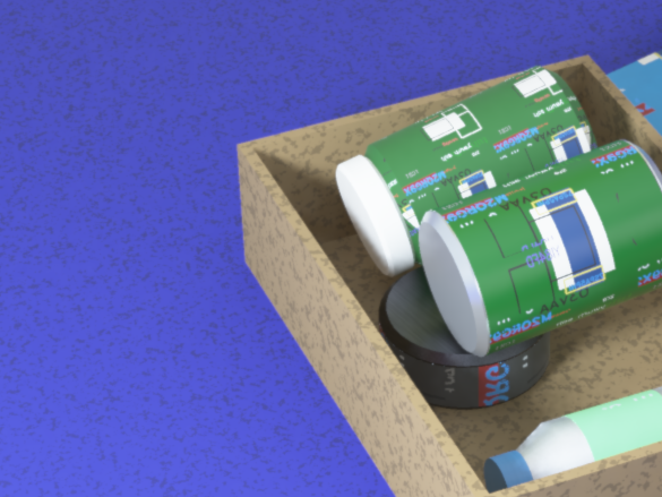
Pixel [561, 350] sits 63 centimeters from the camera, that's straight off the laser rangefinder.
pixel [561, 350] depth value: 63 centimeters
